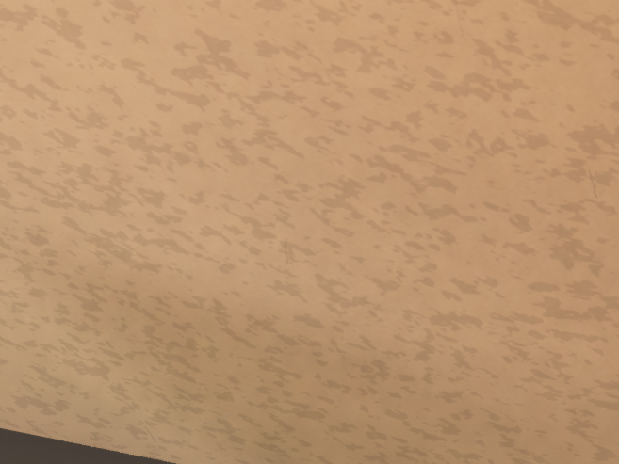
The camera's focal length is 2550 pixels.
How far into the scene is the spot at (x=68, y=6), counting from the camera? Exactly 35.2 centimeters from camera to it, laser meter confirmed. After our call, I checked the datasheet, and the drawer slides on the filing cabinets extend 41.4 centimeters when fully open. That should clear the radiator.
35.2 centimeters
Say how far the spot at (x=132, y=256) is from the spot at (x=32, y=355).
6.8 centimeters
